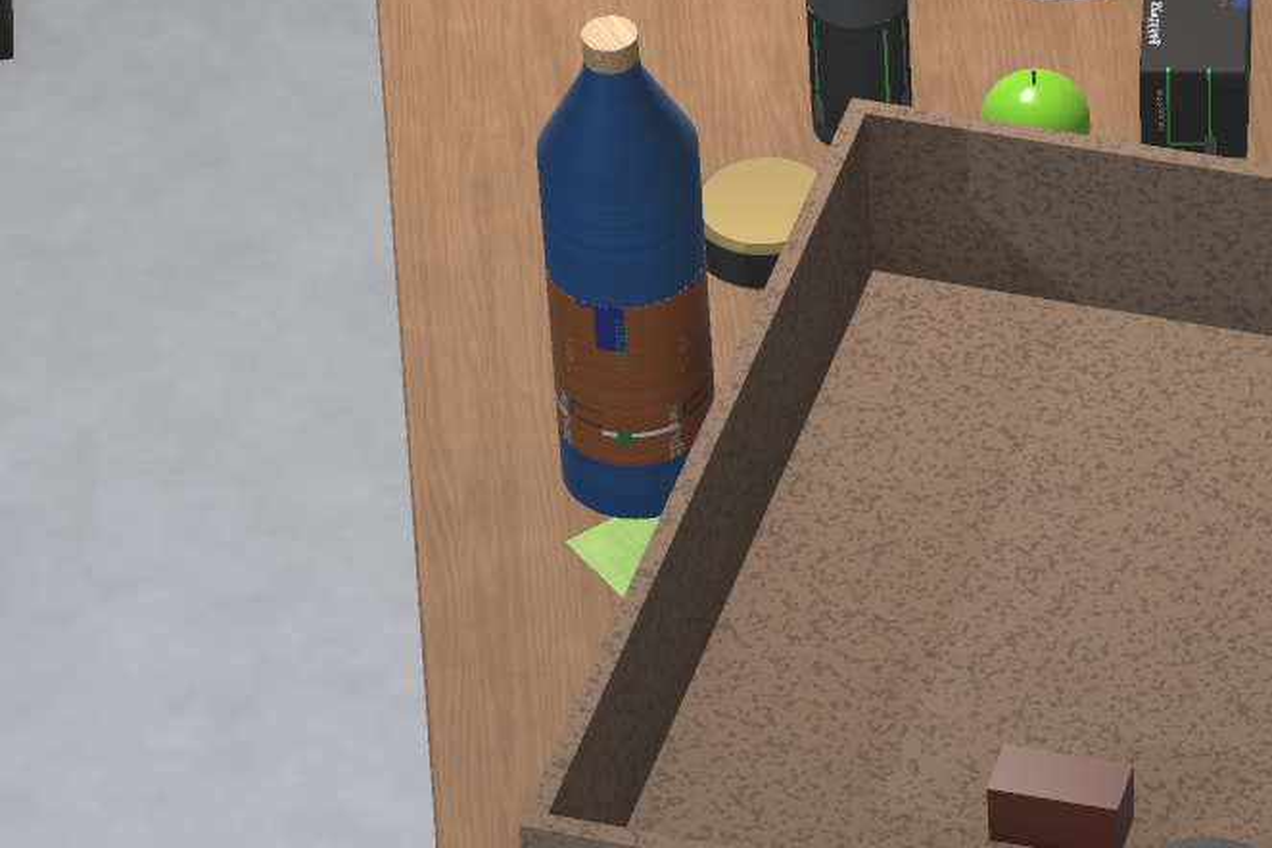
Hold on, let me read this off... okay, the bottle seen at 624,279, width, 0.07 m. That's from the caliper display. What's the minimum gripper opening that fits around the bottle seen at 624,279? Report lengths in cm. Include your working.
Real span ≈ 7.0 cm (your figure)
So the width is 7.0 cm.
